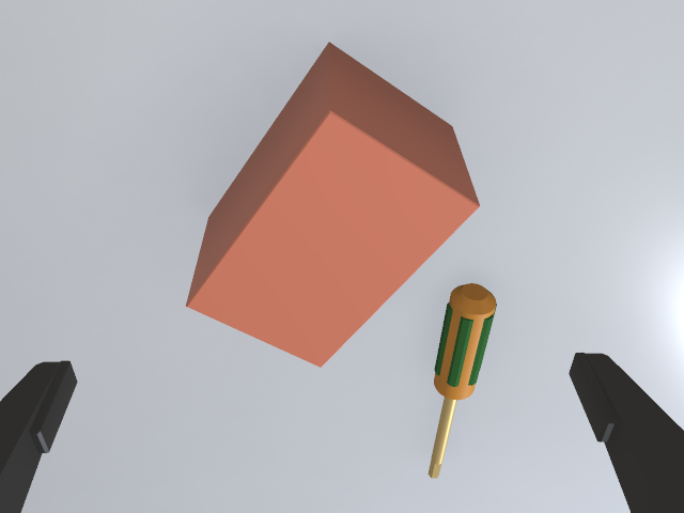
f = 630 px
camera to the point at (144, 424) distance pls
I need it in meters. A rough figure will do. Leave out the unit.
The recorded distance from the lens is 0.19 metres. 0.19
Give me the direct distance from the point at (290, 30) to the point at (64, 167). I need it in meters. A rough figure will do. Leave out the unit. 0.06
